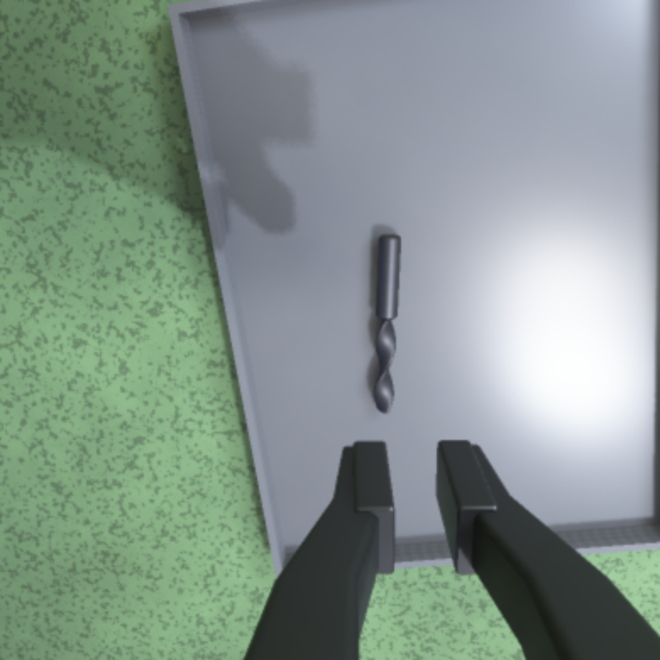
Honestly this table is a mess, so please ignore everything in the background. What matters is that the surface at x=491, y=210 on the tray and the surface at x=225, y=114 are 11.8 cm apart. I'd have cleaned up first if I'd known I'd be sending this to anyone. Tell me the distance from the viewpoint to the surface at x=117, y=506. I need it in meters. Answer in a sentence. The depth is 0.292 metres.
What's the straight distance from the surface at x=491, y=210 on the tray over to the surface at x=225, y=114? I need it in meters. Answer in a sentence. It comes to 0.118 metres.
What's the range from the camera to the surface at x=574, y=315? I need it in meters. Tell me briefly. 0.243 metres.
